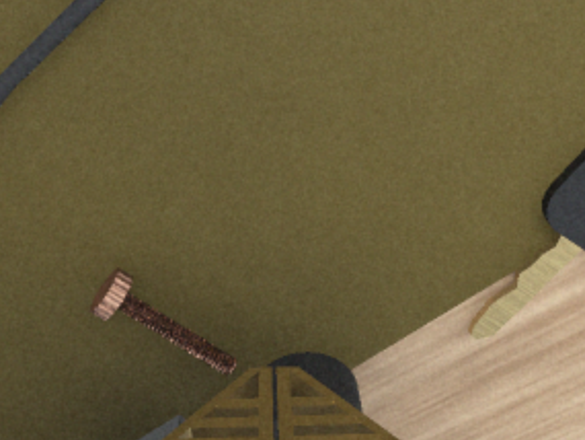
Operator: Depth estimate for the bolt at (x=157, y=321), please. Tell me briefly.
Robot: Around 16.3 cm.
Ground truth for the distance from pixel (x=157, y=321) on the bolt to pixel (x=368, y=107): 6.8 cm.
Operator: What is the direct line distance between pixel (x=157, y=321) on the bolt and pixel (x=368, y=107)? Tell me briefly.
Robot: Based on your figure, 6.8 cm.
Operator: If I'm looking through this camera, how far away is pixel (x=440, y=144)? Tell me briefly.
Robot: The depth is 15.5 cm.
